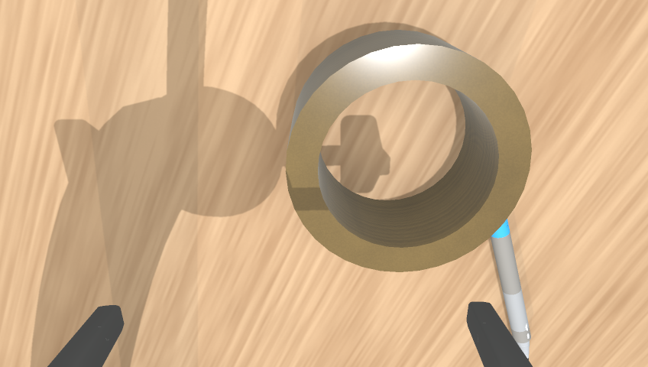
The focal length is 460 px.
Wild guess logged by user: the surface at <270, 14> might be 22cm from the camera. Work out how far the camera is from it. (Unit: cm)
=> Approximately 21.3 centimeters
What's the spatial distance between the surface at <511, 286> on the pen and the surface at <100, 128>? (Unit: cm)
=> Approximately 24 centimeters
